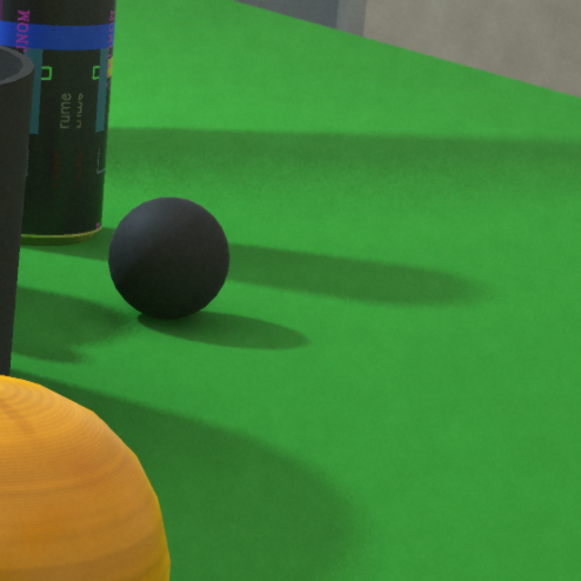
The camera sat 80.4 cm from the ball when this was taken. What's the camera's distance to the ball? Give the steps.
Depth = 80.4 cm (from the question)
There's nothing to calculate: the depth is 80.4 cm.
